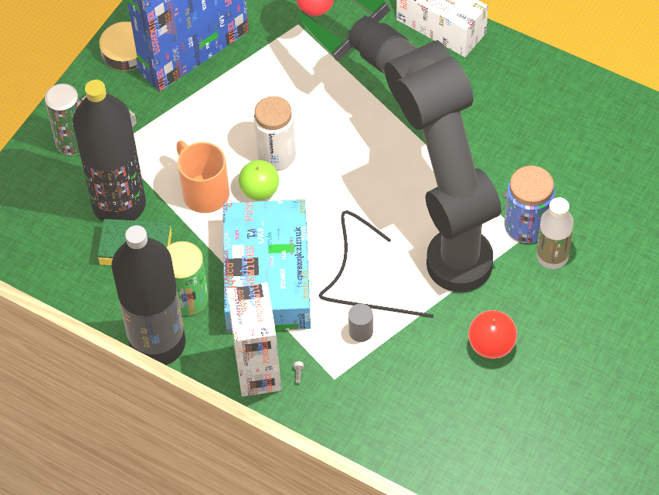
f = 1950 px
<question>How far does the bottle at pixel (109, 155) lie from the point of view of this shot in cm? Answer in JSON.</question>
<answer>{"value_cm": 299}</answer>
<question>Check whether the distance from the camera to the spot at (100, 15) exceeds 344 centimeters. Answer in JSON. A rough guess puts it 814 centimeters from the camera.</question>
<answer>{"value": true}</answer>
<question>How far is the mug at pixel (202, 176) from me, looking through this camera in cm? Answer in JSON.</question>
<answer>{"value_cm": 319}</answer>
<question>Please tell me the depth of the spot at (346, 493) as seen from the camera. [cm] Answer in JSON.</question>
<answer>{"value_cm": 264}</answer>
